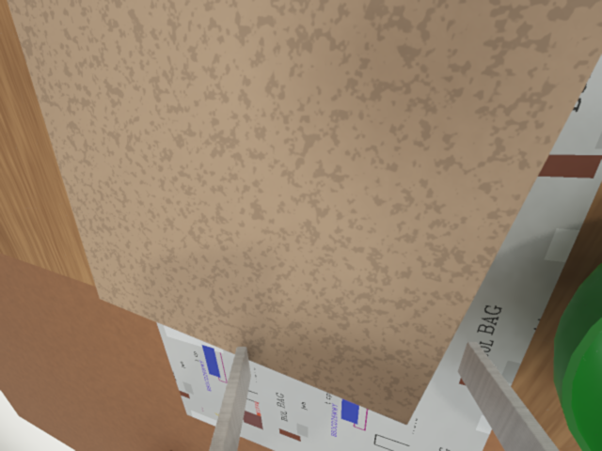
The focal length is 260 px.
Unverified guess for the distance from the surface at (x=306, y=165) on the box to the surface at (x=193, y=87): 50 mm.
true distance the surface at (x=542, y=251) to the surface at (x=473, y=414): 139 mm
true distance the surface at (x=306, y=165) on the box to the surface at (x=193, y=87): 40 mm
